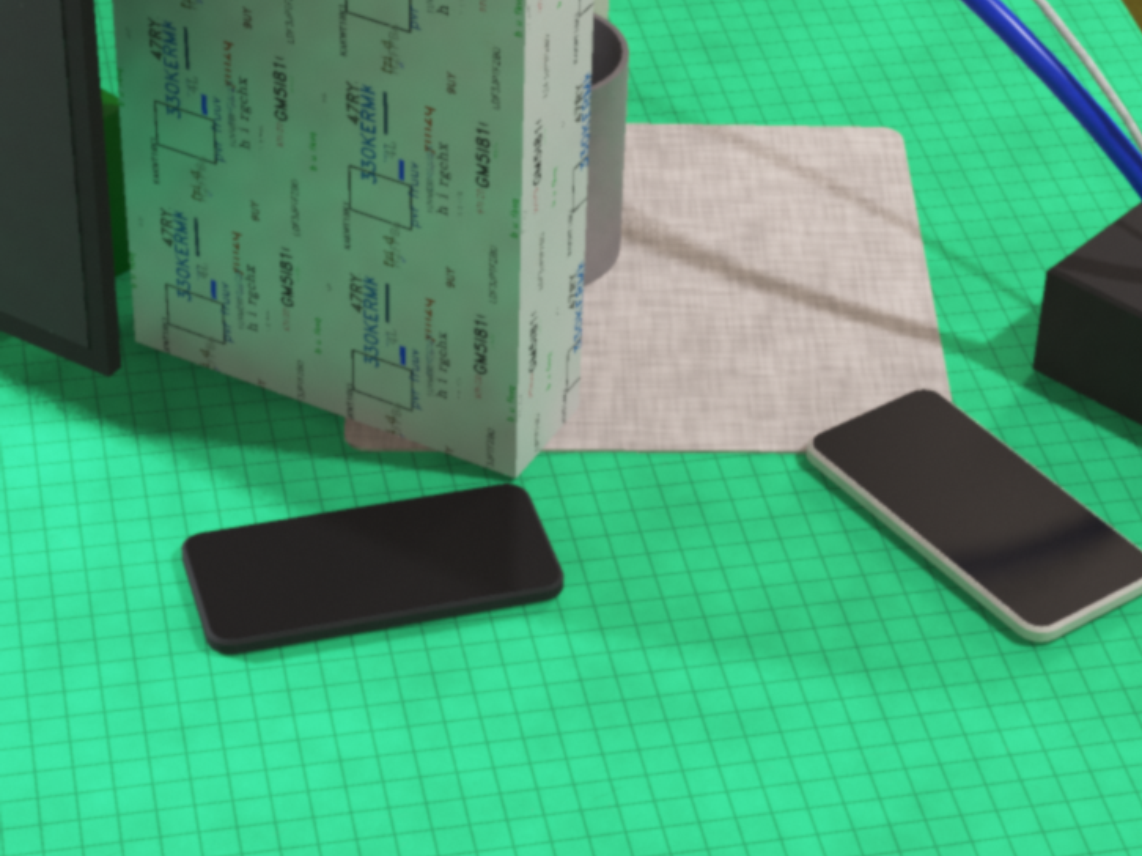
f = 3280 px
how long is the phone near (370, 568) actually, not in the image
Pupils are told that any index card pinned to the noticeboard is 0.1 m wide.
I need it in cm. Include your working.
Distance from the camera ≈ 135.3 cm
Edge pixels: (193, 597), (548, 538)
Size in the image = sqrt((548 - 193)^2 + (597 - 538)^2) = 360 px
Actual size = distance from the camera * size in the image / focal length = 135.3 * 360 / 3280 = 14.9 cm
